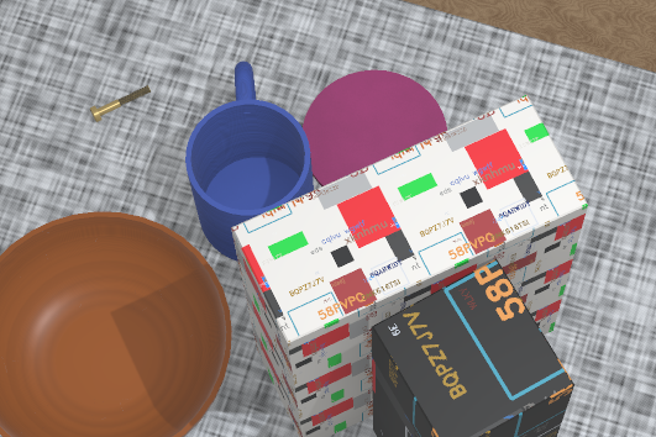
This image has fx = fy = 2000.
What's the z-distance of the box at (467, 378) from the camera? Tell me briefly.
91.4 centimeters from the camera.
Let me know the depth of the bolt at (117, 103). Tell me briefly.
Around 117.6 centimeters.
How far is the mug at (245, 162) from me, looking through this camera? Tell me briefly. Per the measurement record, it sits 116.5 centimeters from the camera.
From what you told me, 116.5 centimeters.
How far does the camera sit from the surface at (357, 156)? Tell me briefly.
116.5 centimeters.
